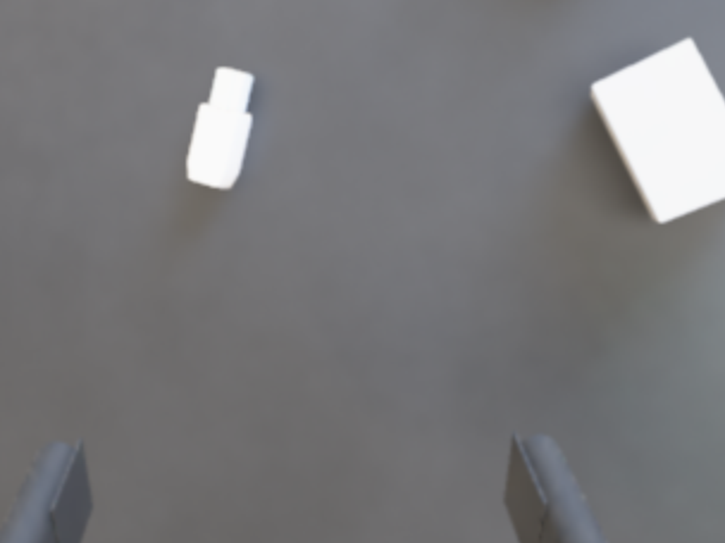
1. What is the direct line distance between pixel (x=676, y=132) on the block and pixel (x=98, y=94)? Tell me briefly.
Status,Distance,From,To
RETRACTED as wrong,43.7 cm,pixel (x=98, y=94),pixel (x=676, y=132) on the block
22.5 cm
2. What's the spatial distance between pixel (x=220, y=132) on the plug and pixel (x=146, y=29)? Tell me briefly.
About 6.5 cm, straight-line.
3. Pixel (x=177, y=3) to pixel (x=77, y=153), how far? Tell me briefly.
8.1 cm
